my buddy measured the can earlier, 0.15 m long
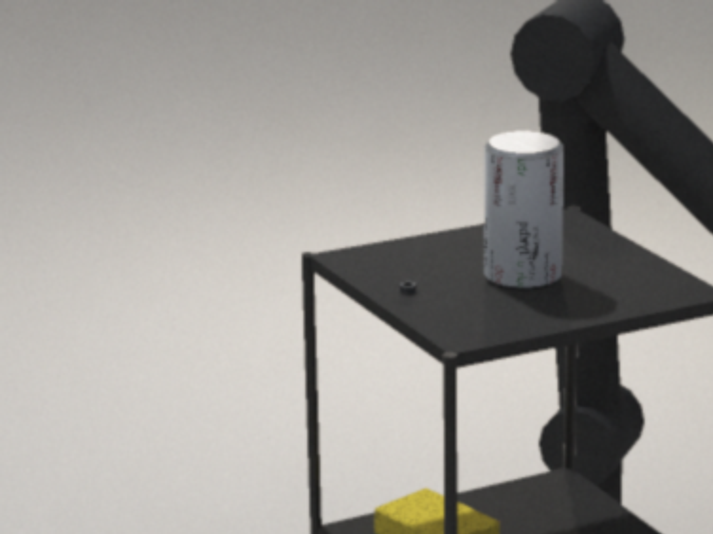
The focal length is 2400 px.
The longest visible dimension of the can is 0.15 m.
